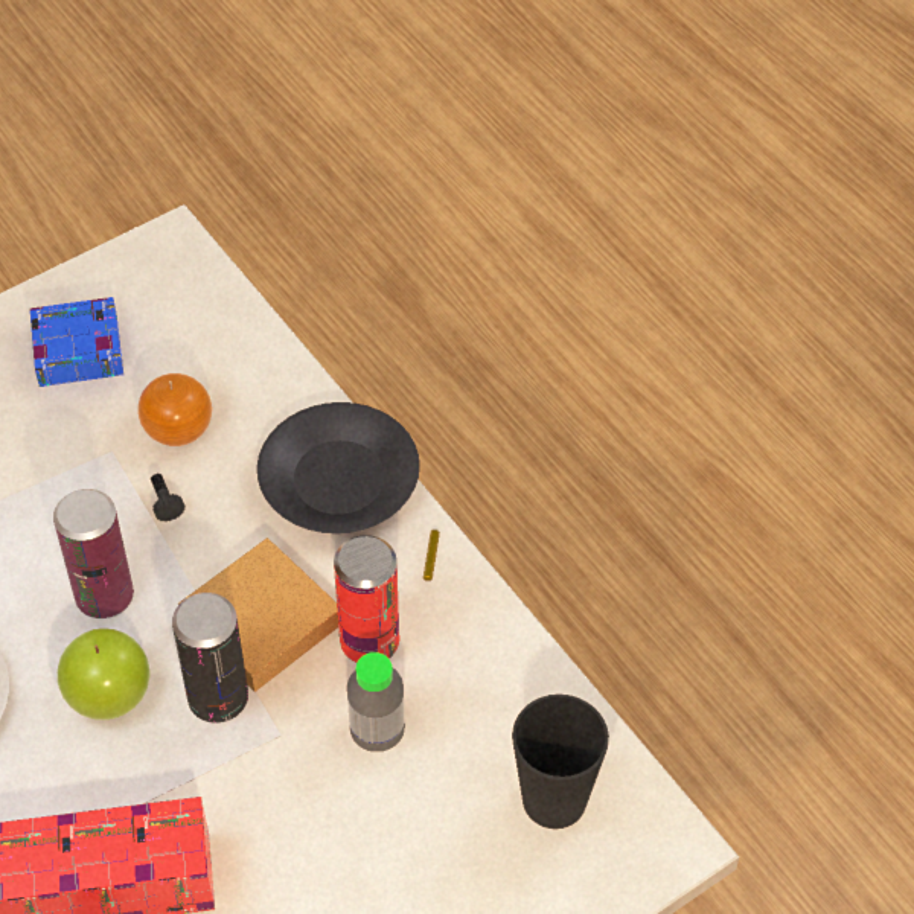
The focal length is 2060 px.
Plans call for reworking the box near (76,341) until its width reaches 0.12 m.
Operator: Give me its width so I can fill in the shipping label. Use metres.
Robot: 0.08 m
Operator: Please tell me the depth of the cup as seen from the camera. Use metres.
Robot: 1.73 m
